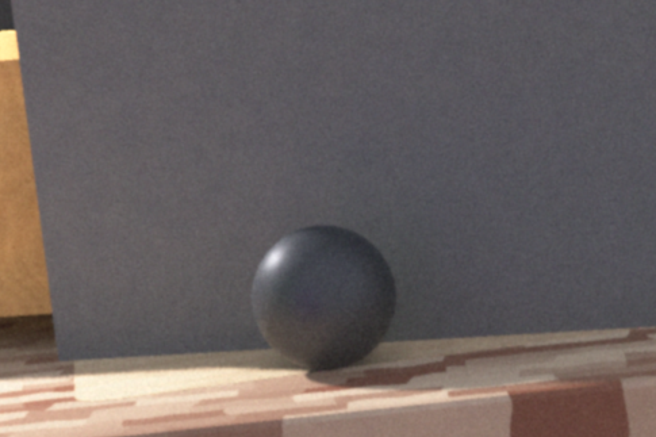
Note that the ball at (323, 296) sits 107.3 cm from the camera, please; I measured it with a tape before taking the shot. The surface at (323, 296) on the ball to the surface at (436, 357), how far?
approximately 5.8 cm
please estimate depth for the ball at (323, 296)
107.3 cm
